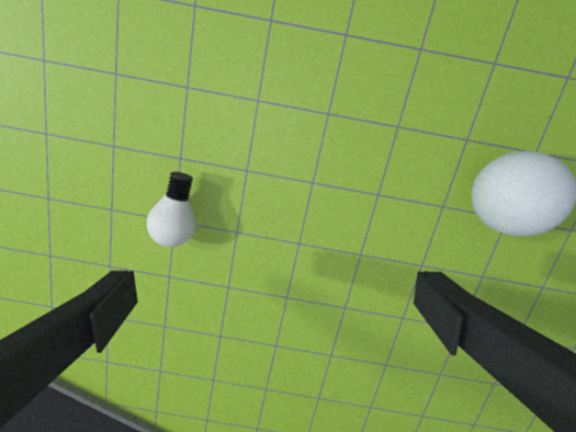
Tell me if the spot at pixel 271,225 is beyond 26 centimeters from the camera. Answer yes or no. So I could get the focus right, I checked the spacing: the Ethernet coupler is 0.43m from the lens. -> no
